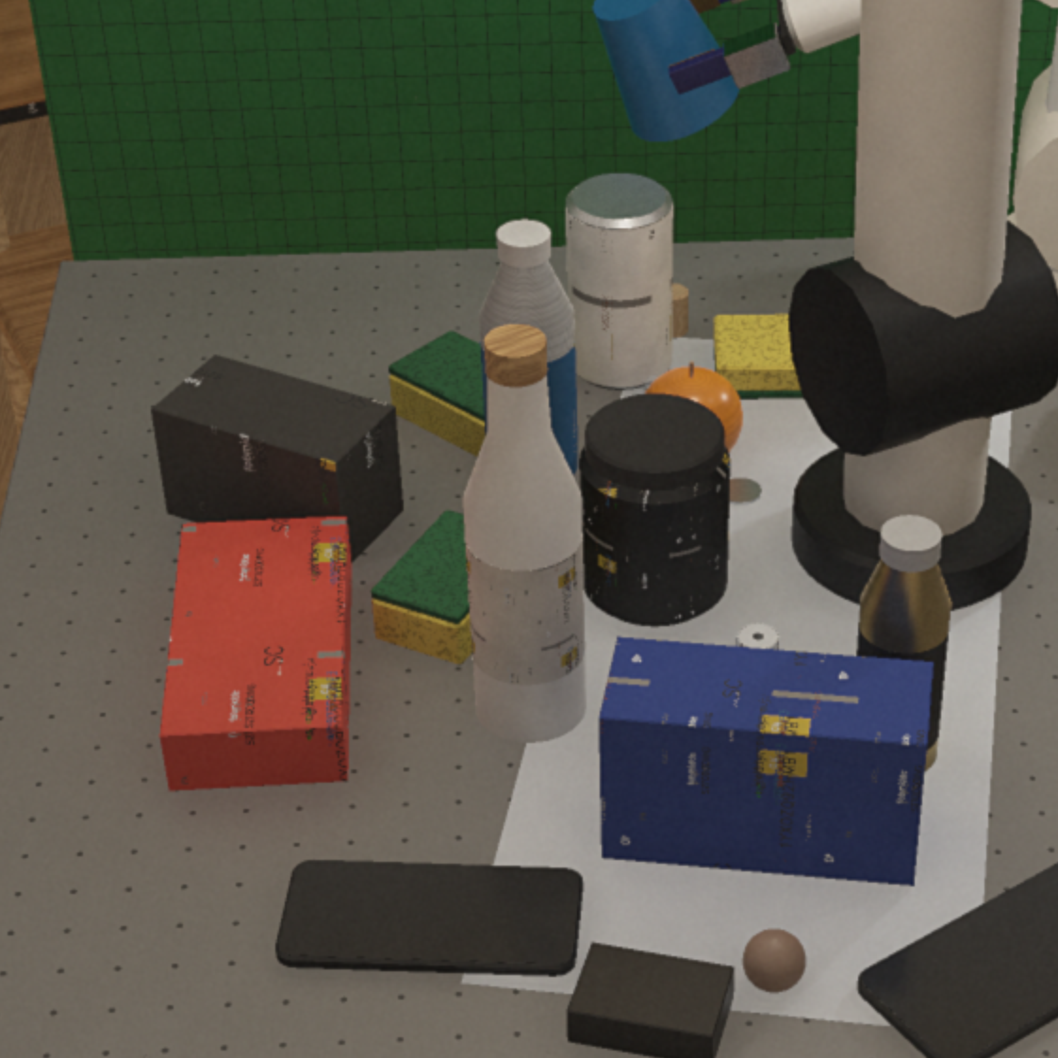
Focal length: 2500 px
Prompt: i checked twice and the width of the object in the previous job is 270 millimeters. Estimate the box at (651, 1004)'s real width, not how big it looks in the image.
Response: 49 millimeters.

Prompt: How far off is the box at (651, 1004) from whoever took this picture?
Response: 1162 millimeters.

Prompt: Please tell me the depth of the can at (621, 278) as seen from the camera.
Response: 1538 millimeters.

